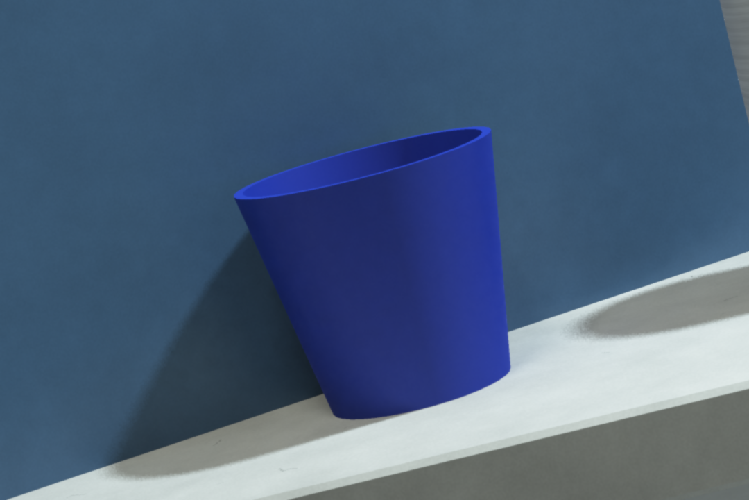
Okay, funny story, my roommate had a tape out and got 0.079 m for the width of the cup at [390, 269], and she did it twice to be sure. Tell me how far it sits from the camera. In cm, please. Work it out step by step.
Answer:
True size ≈ 7.9 cm (given)
Endpoints: (283, 305), (501, 251)
Size in the image = √((501 - 283)² + (305 - 251)²) = 225 px
Focal length ≈ 2660 px
Distance from the camera = focal length · true size / size in the image = 2660 · 7.9 / 225 = 93.4 cm
